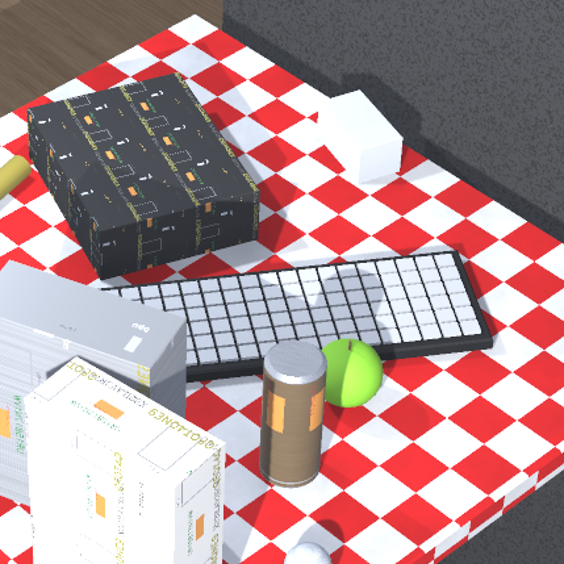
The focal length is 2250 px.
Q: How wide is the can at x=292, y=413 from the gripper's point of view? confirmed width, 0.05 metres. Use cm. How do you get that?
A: True span = 5.0 cm, as given
Answer: 5.0 cm
